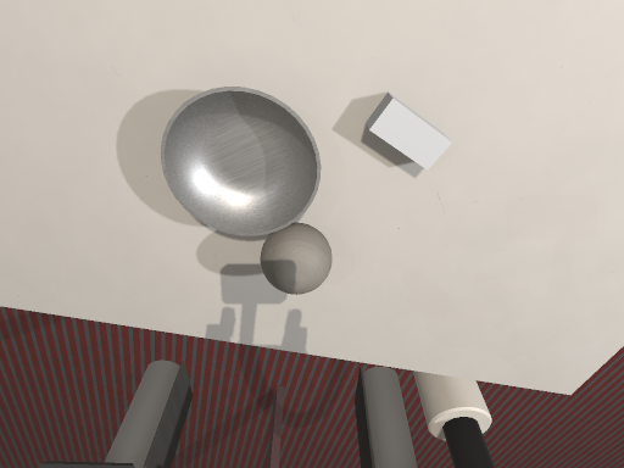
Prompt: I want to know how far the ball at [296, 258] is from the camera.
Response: 0.305 m

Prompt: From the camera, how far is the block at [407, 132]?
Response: 0.284 m

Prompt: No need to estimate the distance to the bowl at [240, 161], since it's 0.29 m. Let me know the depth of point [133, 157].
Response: 0.292 m

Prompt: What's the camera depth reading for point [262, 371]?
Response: 1.767 m

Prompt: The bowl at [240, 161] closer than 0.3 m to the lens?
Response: yes

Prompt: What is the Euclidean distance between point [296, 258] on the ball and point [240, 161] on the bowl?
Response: 0.09 m

